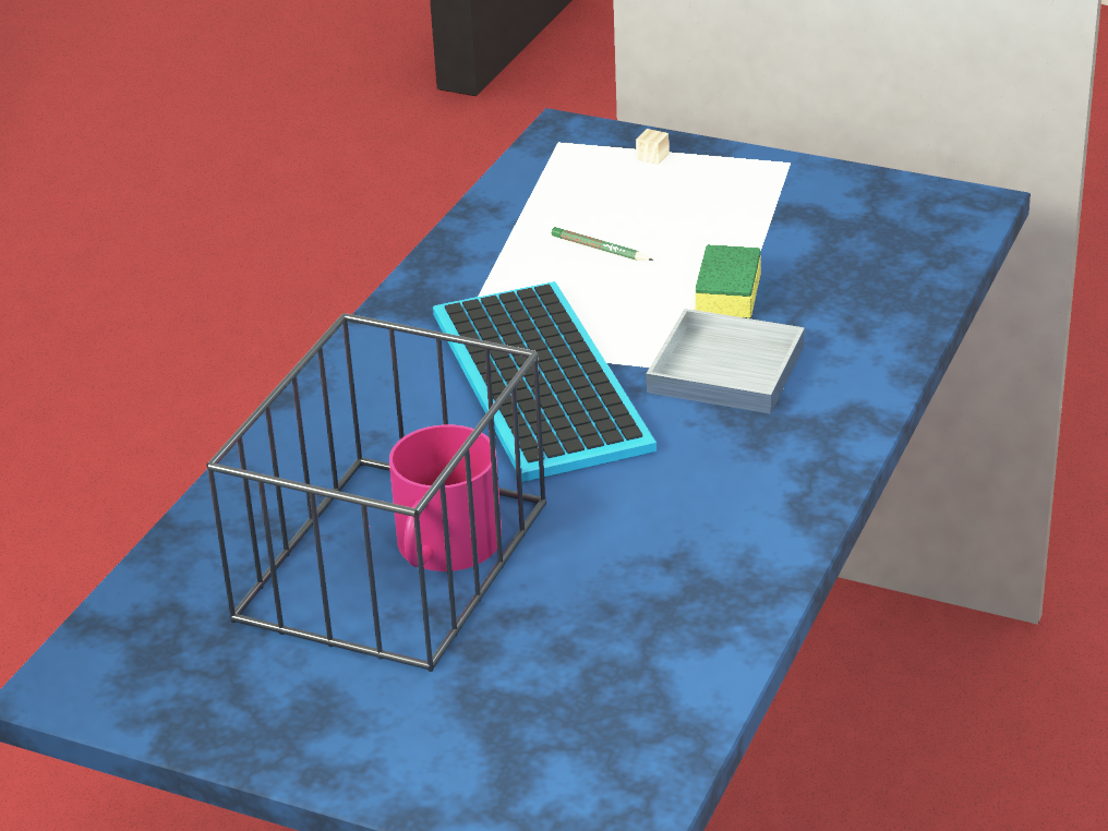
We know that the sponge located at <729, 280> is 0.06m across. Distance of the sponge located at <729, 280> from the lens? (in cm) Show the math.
True span = 6.0 cm (your figure)
Opposite edges: (699, 274), (757, 283)
Span in the image = sqrt((757 - 699)**2 + (283 - 274)**2) = 59 px
Focal length ~ 2300 px
Depth = focal length * true span / span in the image = 2300 * 6.0 / 59 = 233.9 cm
